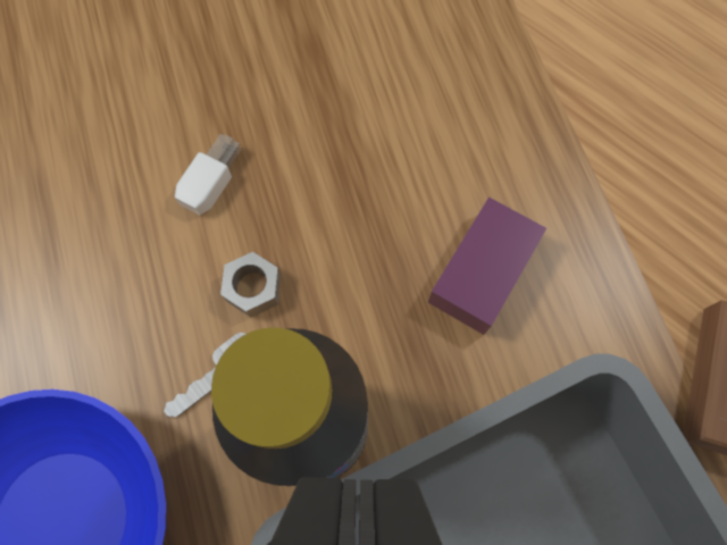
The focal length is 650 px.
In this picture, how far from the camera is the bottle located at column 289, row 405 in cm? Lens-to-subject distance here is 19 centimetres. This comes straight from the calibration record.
19
